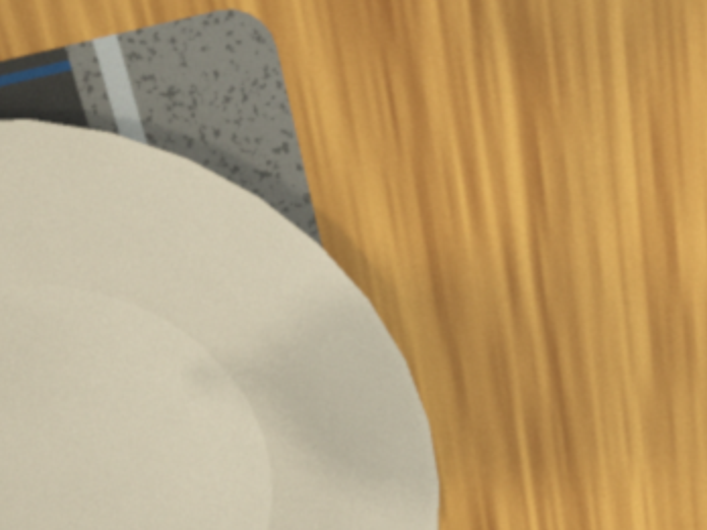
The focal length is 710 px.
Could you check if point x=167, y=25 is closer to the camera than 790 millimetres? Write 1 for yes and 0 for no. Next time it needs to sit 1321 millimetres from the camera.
1

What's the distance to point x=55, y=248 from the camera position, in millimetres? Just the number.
207

